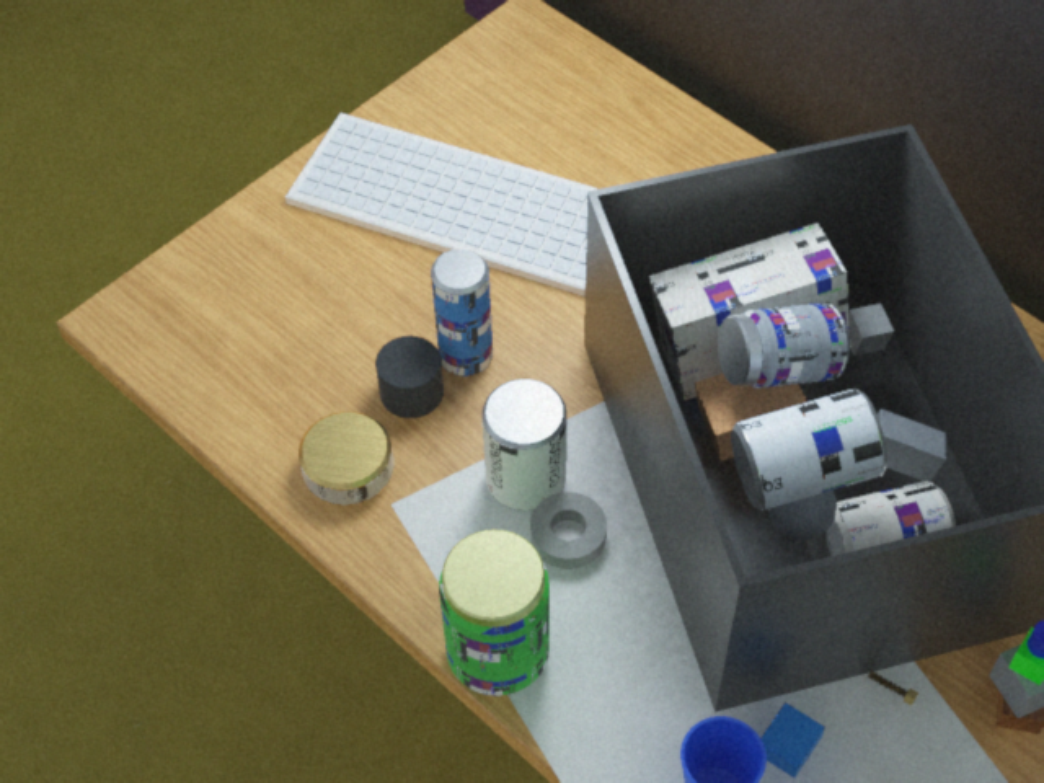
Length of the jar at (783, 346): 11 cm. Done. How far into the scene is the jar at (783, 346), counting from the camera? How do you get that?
Actual size: about 11.0 cm (your figure)
Edges: (718, 353), (849, 338)
Size in pixels = sqrt((849 - 718)^2 + (353 - 338)^2) = 132 px
Focal length: about 1630 px
Distance = focal length * actual size / size in pixels = 1630 * 11.0 / 132 = 135.8 cm
